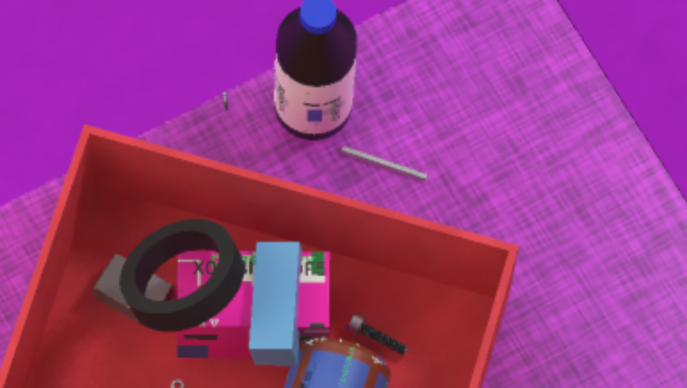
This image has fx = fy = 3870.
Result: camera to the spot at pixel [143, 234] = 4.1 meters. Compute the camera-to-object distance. 4.1 meters
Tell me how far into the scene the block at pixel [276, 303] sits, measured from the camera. 3.9 meters
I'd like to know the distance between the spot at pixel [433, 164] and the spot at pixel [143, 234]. 0.3 meters
